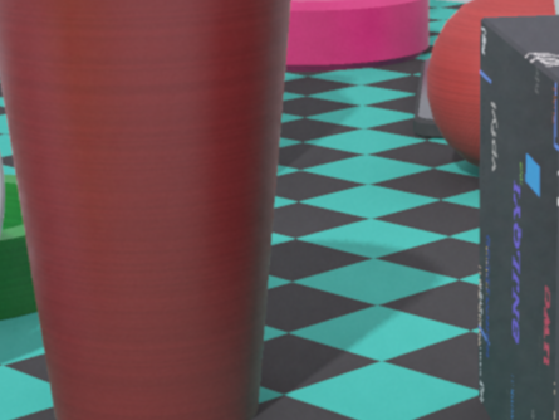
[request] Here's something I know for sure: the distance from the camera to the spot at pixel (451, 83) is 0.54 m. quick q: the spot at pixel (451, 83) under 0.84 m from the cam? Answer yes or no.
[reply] Yes.
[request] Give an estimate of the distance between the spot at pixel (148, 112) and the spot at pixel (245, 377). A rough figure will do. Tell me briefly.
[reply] I get 0.06 m.
